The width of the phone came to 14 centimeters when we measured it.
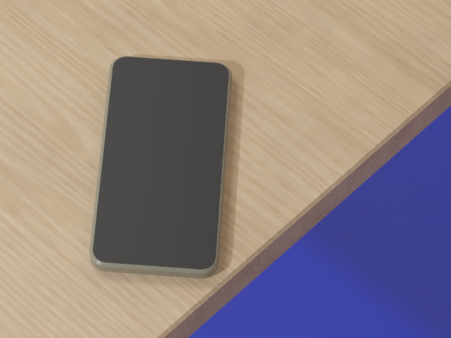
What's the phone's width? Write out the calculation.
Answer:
Physical size ≈ 14.0 cm, as given
So the width is 14.0 cm.
